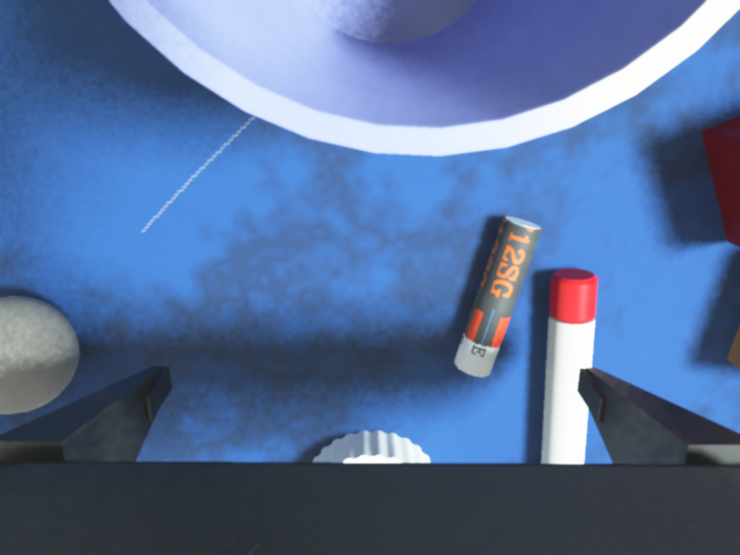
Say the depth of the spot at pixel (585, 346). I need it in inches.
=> About 6.4 inches.
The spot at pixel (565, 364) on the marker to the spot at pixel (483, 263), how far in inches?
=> I'd say 1.4 inches.
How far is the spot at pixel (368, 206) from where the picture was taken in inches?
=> Roughly 6.3 inches from the viewpoint.
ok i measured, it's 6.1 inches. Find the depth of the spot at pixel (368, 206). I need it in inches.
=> From what you told me, 6.1 inches.
